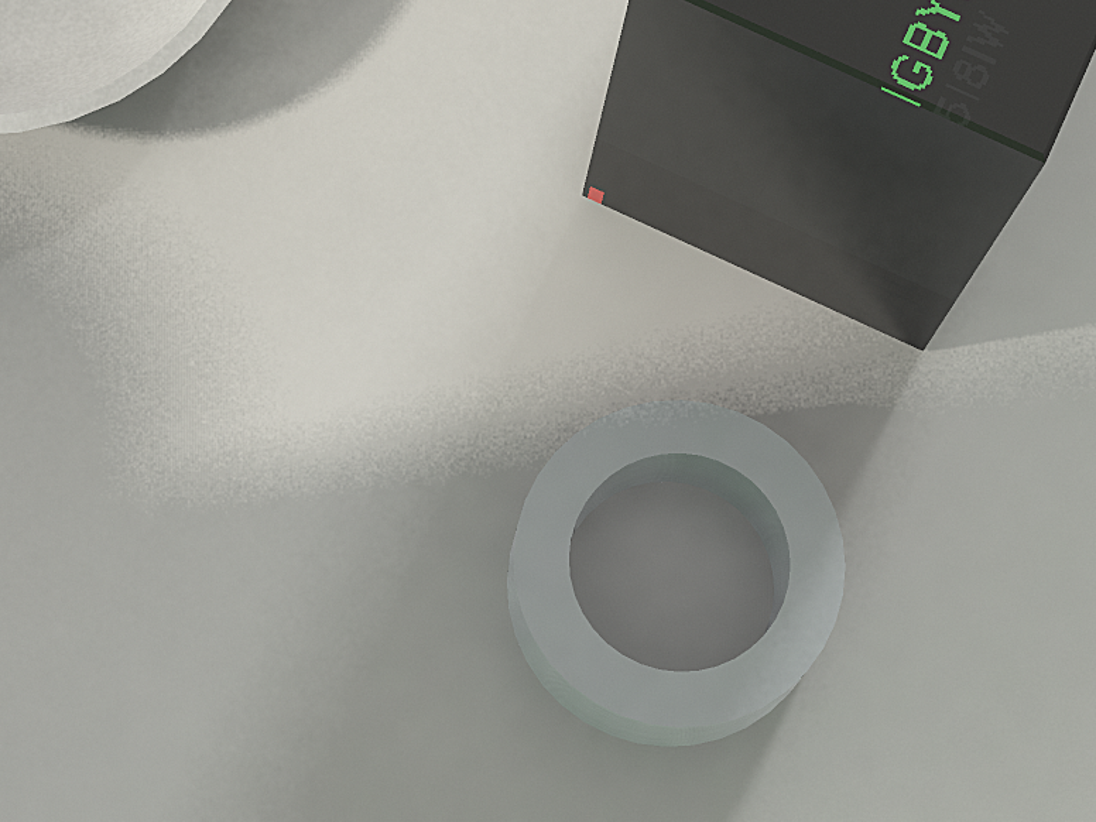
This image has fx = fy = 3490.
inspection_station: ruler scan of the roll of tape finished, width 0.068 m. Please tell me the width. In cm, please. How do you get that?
Physical size = 6.8 cm (given)
So the width is 6.8 cm.
